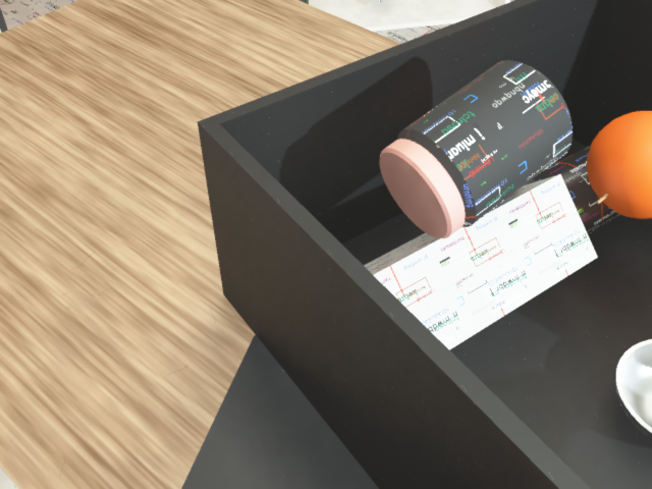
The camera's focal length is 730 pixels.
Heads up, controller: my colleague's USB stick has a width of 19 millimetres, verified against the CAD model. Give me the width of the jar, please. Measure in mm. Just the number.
75
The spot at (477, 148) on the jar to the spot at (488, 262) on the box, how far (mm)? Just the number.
90
